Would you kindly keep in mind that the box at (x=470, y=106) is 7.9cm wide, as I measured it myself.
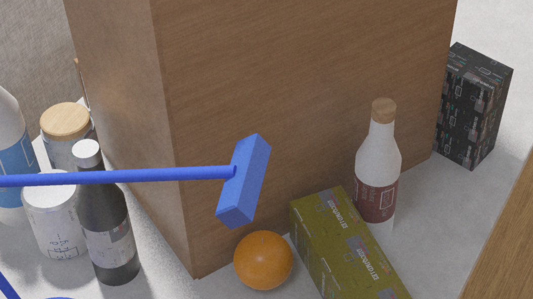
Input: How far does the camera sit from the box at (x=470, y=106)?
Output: 95.4cm from the camera.
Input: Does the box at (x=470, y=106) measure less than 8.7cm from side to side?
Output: yes
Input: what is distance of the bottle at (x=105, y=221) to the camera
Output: The camera is 80.9cm from the bottle at (x=105, y=221).
